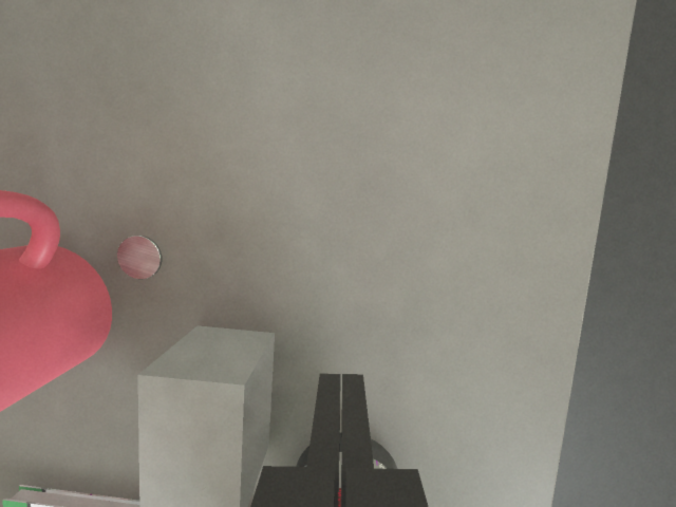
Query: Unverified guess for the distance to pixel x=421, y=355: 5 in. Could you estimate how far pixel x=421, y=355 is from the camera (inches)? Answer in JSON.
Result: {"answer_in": 7.3}
